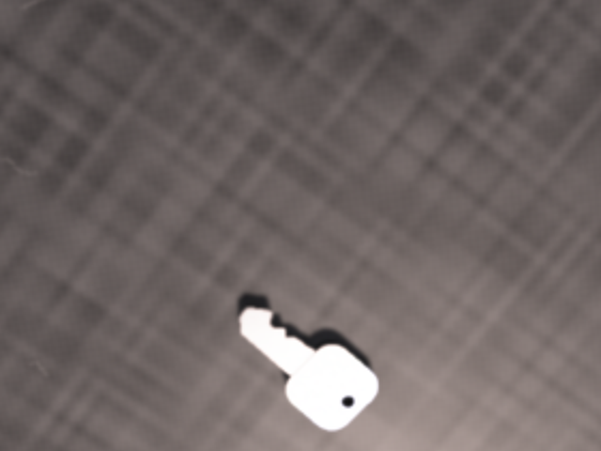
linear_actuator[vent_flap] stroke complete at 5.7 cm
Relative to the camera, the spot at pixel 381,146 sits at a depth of 21 cm.
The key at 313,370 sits 22.2 cm from the camera.
